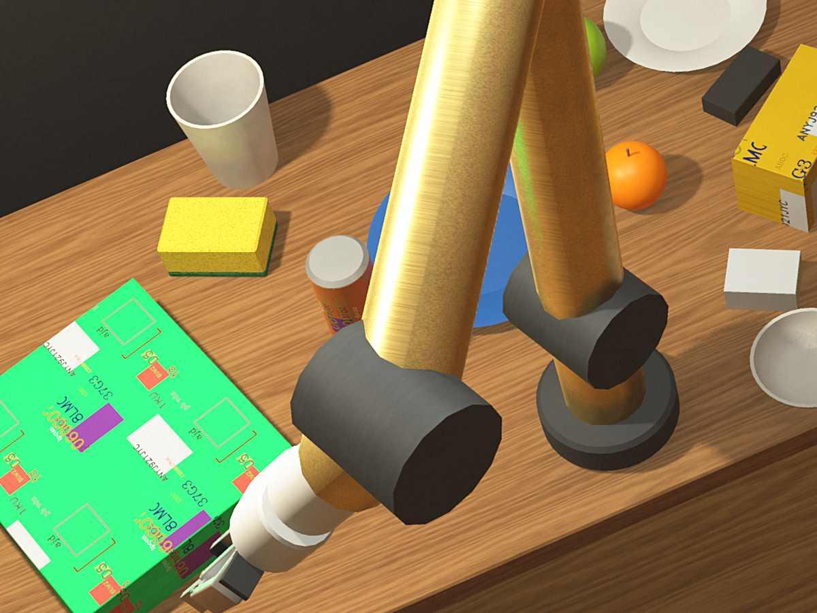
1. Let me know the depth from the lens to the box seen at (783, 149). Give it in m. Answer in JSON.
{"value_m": 1.95}
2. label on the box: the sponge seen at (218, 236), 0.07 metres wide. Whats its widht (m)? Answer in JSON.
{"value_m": 0.07}
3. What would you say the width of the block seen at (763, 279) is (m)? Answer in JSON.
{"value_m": 0.06}
